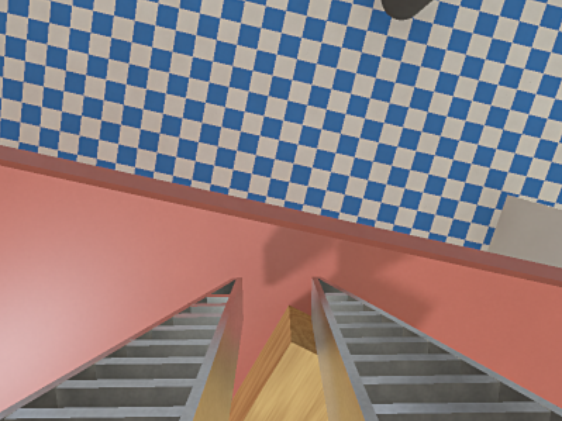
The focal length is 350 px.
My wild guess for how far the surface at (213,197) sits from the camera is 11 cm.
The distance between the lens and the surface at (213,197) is 15 cm.
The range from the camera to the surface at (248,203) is 15 cm.
